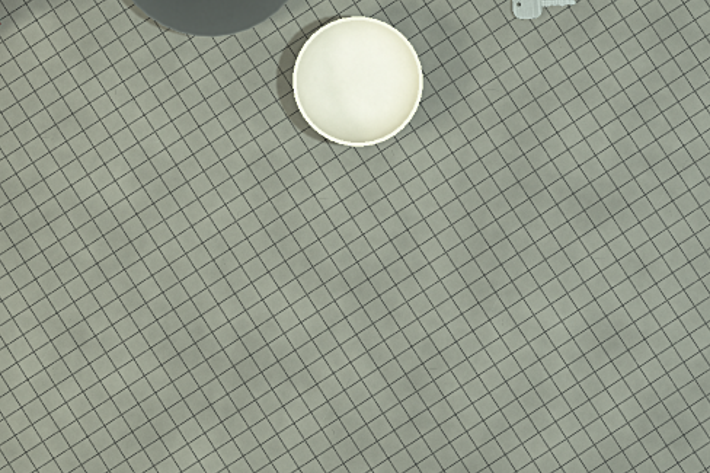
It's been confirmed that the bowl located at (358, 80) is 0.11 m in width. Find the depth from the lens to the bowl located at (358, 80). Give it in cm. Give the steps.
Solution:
True size = 11.0 cm (as stated)
Edges: (293, 81), (422, 81)
Size in the image = 422 - 293 = 129 px
Focal length ≈ 2310 px
Depth = focal length × true size / size in the image = 2310 × 11.0 / 129 = 197.0 cm
